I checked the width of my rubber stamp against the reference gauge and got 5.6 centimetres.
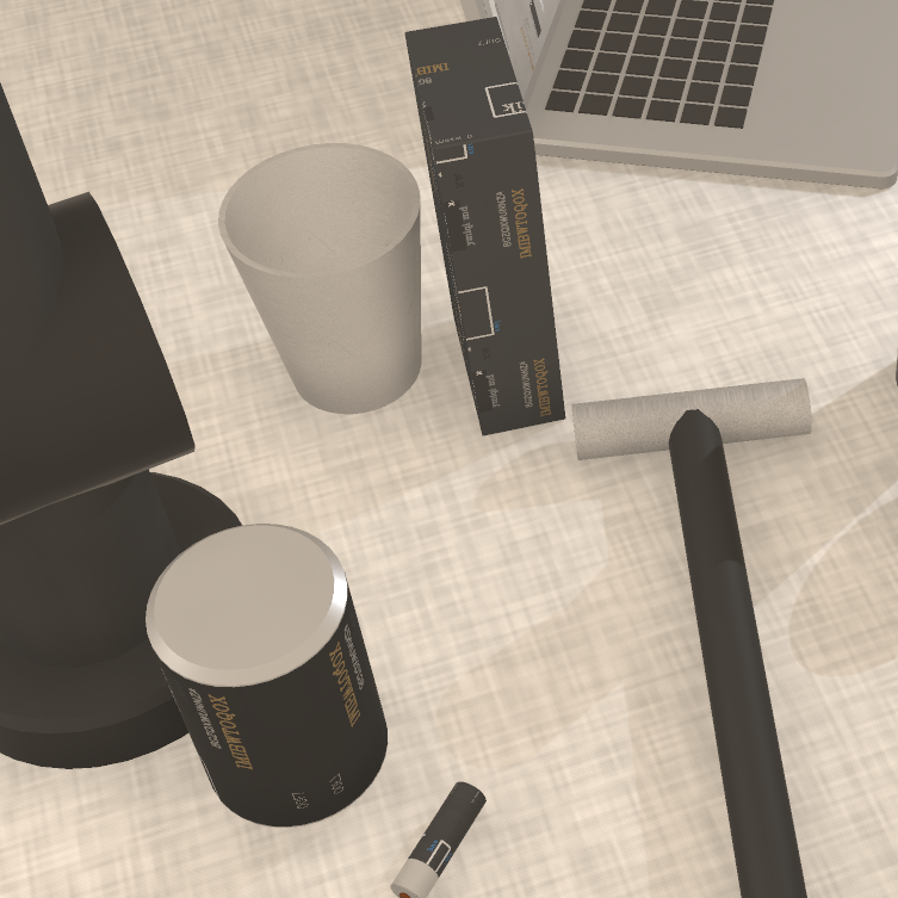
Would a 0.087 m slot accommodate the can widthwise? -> yep
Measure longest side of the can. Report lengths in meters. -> Around 0.125 m, longest side.
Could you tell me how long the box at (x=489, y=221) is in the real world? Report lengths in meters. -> 0.192 m end to end.
